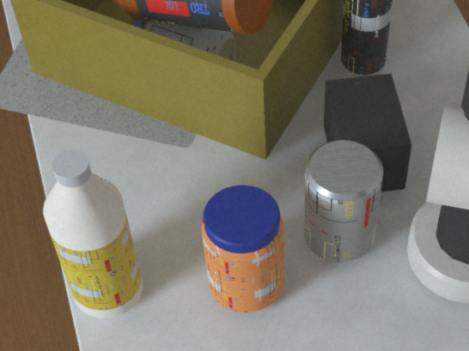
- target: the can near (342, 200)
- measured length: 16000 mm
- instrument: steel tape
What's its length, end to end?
16000 mm can't be right. It looks like about 123 mm.
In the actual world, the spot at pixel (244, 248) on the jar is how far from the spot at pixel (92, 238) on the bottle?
132 mm
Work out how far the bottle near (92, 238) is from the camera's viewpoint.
843 mm
